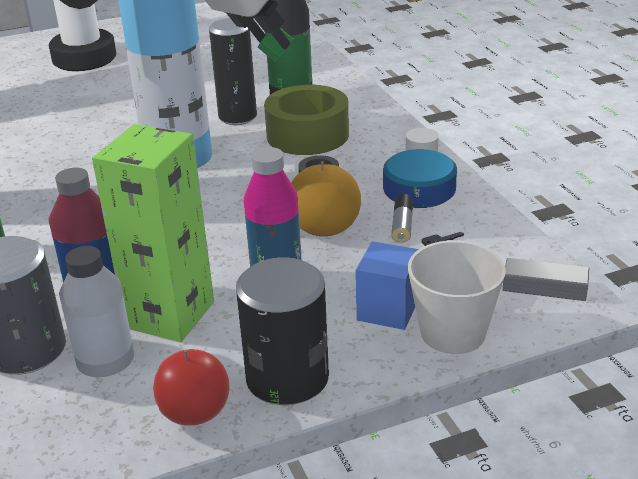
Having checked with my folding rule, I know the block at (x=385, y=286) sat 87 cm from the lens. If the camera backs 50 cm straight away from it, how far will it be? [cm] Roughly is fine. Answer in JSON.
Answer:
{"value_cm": 137}
